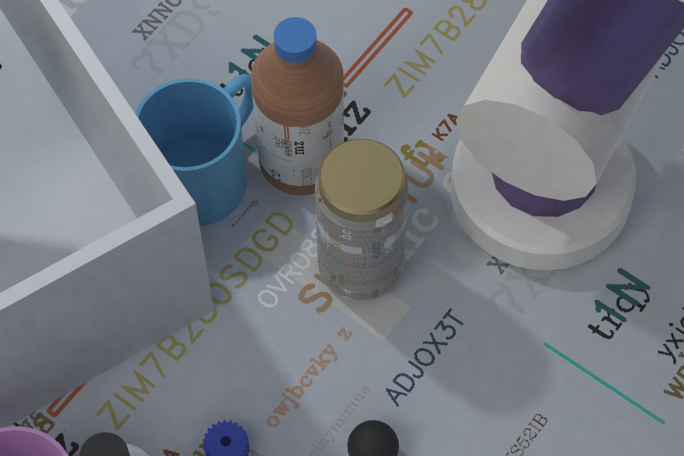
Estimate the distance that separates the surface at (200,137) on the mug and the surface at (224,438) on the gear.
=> 10.1 inches
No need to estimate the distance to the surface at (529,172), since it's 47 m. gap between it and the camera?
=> I think there's been a mix-up: it looks like 47.4 inches, not 47 m.
